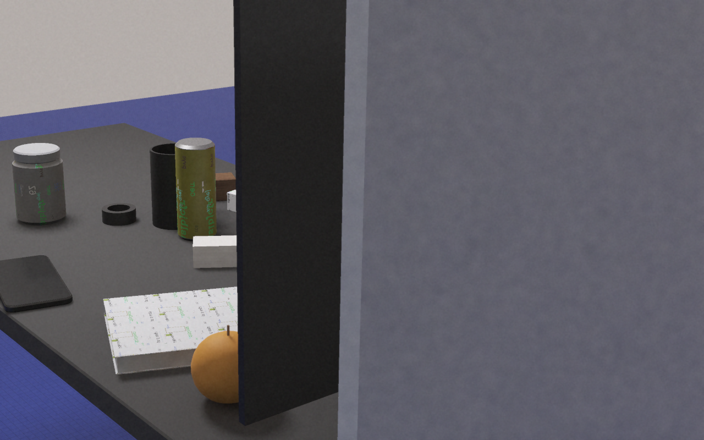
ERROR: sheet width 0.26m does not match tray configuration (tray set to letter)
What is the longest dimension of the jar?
approximately 0.12m
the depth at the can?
approximately 1.38m
